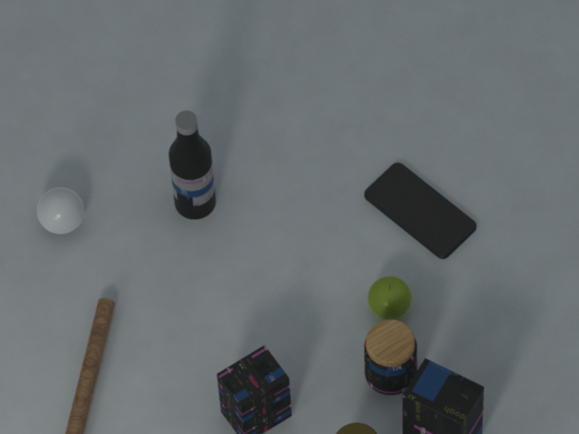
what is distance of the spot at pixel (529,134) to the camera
508 centimeters

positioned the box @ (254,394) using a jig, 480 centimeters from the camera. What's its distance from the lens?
480 centimeters

